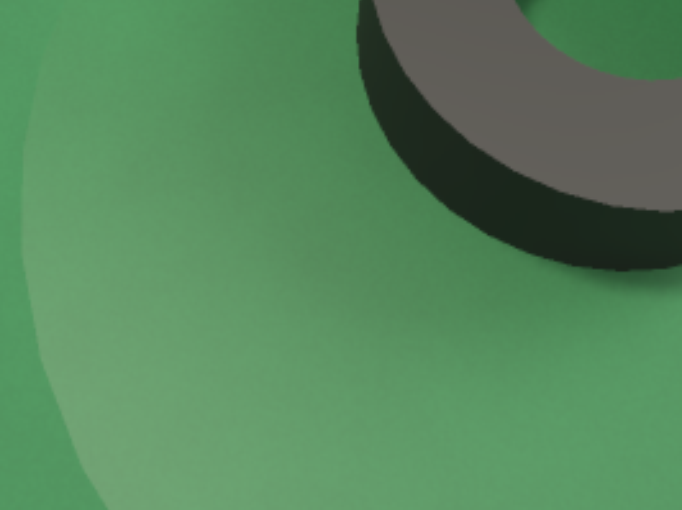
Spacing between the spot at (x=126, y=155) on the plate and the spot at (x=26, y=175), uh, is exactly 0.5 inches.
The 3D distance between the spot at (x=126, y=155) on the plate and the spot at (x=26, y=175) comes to 0.5 inches.
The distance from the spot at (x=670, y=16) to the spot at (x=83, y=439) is 3.7 inches.
